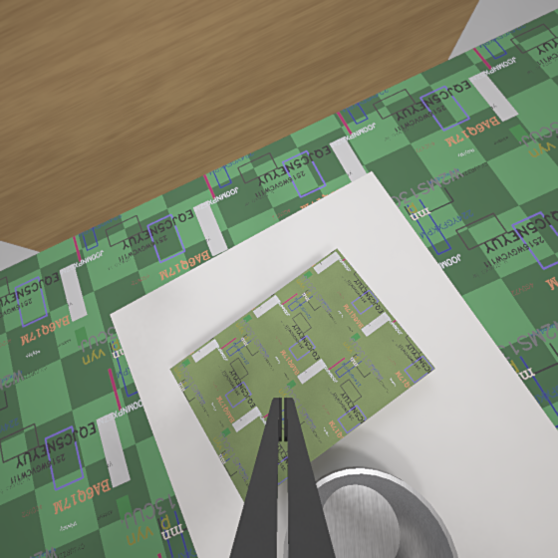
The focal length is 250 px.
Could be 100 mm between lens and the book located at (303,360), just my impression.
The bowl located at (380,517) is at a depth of 201 mm.
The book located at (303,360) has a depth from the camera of 204 mm.
